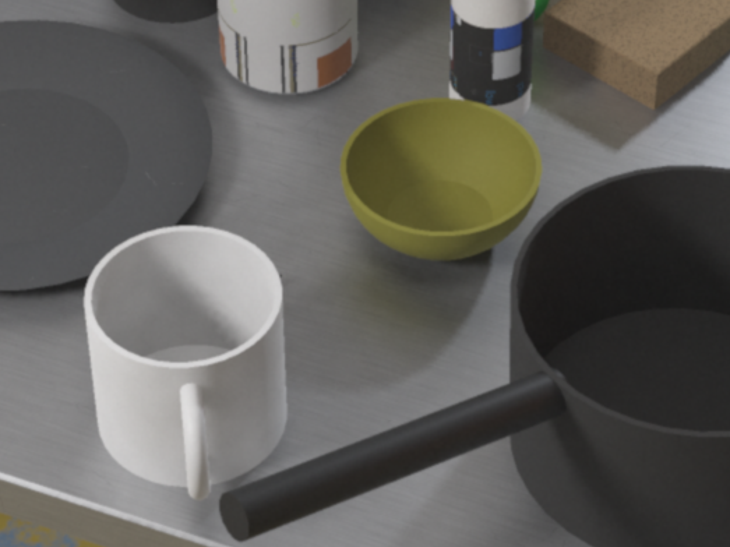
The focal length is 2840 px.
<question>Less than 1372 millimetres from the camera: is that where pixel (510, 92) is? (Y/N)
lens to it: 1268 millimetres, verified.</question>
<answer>Y</answer>
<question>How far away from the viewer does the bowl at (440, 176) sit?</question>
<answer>1251 millimetres</answer>
